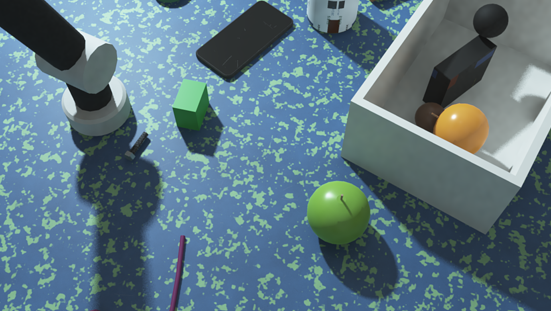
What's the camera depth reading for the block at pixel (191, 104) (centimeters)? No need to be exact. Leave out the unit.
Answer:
76
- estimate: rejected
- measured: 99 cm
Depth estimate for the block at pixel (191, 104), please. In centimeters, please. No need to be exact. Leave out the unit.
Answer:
99
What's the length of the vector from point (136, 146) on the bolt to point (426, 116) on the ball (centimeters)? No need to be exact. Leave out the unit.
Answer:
48
